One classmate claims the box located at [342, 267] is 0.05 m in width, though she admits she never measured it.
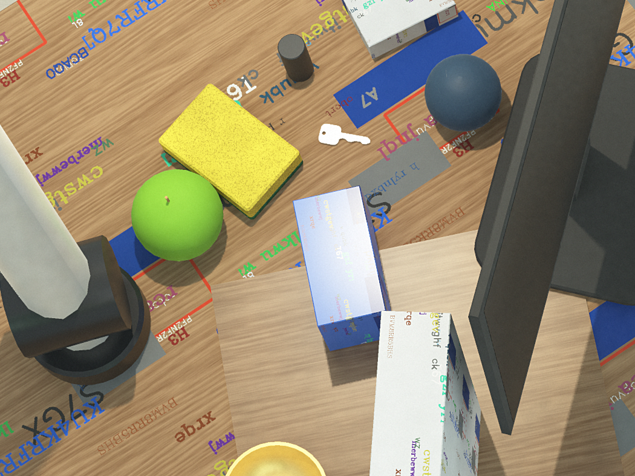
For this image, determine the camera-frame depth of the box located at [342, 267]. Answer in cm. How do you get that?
Actual size ≈ 6.4 cm
Edges: (307, 276), (379, 260)
Apparent size = √((379 - 307)² + (276 - 260)²) = 74 px
Focal length ≈ 2270 px
Depth = focal length · actual size / apparent size = 2270 · 6.4 / 74 = 196.3 cm
